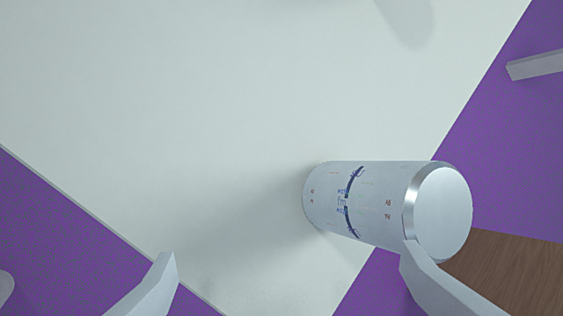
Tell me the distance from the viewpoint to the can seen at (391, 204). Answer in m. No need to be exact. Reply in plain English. The can seen at (391, 204) is at a depth of 0.2 m.
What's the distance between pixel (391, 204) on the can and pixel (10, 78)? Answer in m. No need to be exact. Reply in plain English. Between pixel (391, 204) on the can and pixel (10, 78), the distance is 0.25 m.
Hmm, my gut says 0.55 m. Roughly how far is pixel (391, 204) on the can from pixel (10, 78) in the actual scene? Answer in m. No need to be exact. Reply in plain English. The distance from pixel (391, 204) on the can to pixel (10, 78) is 0.25 m.
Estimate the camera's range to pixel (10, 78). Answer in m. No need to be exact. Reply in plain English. Pixel (10, 78) is at a depth of 0.2 m.
